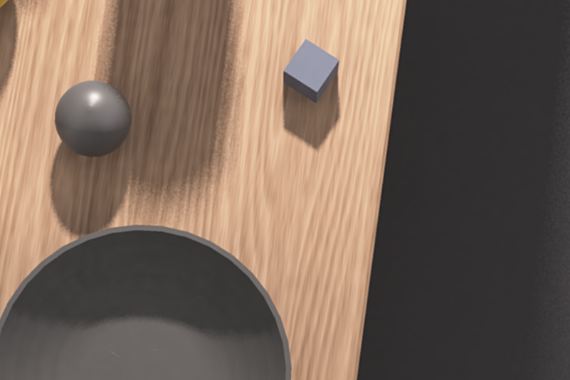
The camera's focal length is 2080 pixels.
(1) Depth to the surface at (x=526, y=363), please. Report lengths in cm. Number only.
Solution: 204.8
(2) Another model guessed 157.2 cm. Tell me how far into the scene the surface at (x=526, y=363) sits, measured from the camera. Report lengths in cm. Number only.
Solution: 204.8
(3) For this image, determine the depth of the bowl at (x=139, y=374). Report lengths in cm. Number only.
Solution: 113.8
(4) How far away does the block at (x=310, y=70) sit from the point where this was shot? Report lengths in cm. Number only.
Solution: 116.1
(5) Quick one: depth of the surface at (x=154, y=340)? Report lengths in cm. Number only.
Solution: 114.2
